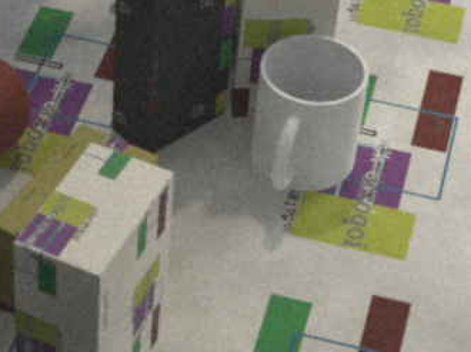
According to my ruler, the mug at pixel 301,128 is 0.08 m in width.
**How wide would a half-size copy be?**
Going by the figure you gave, it's 0.04 m.

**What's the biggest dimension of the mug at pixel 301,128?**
0.12 m end to end.

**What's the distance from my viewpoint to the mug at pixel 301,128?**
That's 1.28 m.

